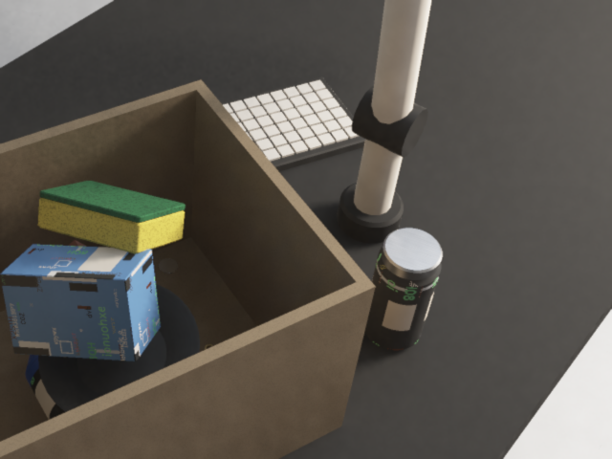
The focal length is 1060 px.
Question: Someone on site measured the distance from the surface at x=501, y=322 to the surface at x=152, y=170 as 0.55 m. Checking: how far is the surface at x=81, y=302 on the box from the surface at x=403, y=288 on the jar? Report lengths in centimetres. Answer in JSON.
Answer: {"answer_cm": 43.1}

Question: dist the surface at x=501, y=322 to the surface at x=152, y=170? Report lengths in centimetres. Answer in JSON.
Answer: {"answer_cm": 55}

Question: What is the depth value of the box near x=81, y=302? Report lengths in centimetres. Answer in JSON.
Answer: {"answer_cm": 116.8}

